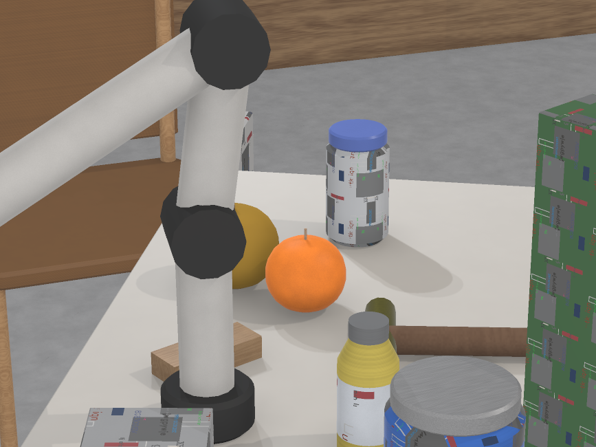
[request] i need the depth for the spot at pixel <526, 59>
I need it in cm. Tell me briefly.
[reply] In camera coordinates, the spot at pixel <526, 59> has a depth of 508.3 centimeters.
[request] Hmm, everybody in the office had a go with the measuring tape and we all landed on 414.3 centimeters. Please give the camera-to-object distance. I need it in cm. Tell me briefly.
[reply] The camera is separated from the spot at pixel <526, 59> by 414.3 centimeters.
